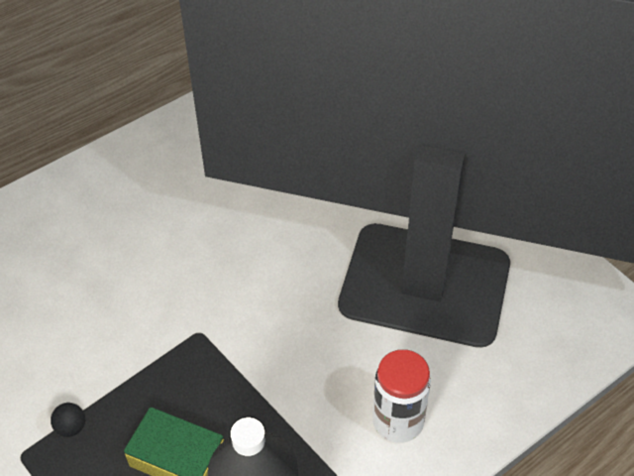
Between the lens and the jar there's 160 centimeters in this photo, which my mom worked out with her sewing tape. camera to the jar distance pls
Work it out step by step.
Distance ≈ 160.0 cm (as stated)
So the depth is 160.0 cm.
